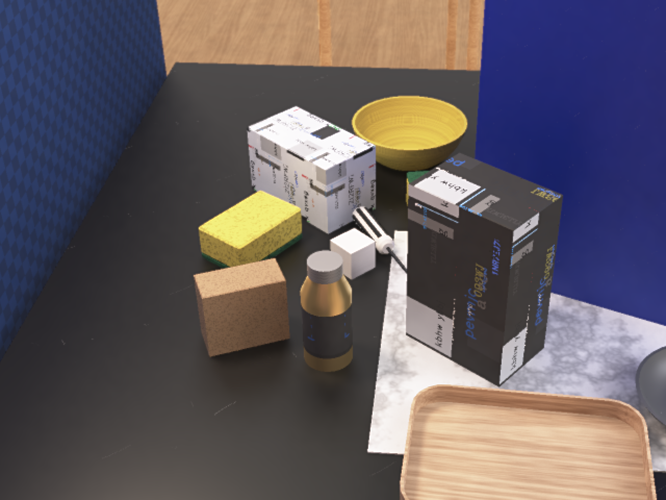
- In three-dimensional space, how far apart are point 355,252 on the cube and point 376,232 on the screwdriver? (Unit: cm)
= 5.4
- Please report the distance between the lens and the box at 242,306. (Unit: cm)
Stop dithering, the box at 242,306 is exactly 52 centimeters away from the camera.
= 52
